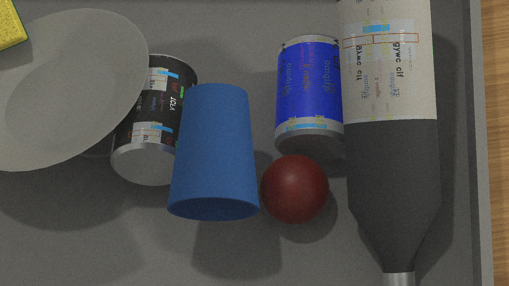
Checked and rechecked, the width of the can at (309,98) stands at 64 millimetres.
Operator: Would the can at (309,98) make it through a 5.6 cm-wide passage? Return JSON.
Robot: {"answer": false}
